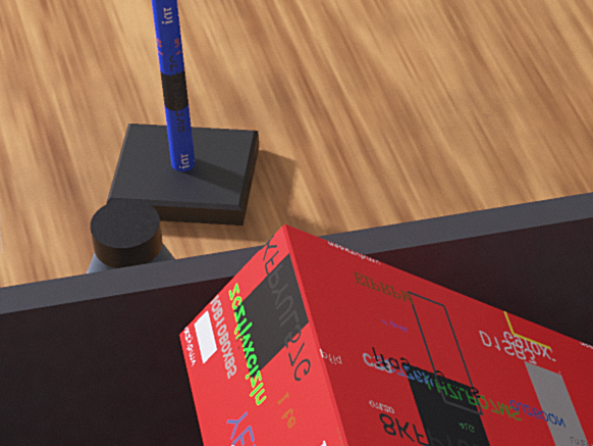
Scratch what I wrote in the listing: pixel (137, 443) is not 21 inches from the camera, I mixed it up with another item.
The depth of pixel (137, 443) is 27.7 inches.
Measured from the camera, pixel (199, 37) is 42.8 inches away.
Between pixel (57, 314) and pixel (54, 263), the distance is 12.6 inches.
